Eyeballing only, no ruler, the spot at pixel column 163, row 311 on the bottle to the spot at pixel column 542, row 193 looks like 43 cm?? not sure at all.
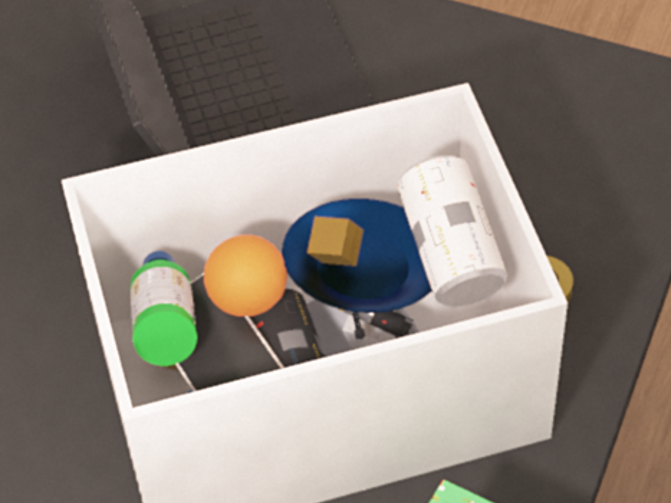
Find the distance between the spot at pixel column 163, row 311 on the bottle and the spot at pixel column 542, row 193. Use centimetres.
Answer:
roughly 49 cm
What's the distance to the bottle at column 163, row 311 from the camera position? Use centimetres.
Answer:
Roughly 156 cm from the viewpoint.
